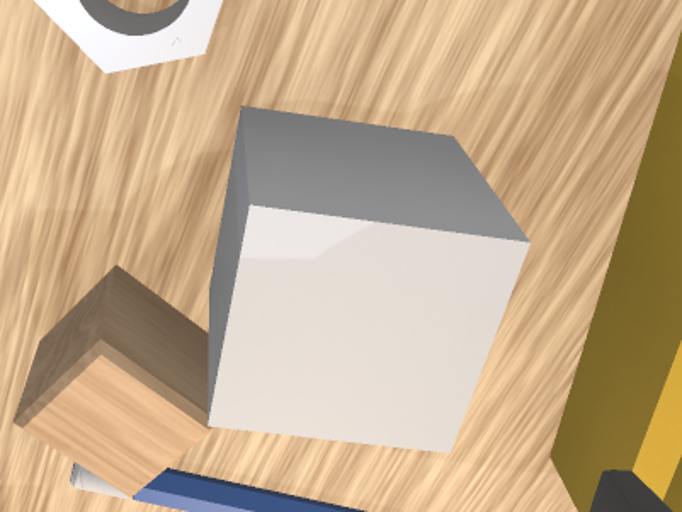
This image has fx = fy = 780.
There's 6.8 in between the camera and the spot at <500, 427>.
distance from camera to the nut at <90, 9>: 4.2 in
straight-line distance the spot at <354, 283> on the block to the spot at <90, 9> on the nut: 2.1 in
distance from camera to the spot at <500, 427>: 6.8 in
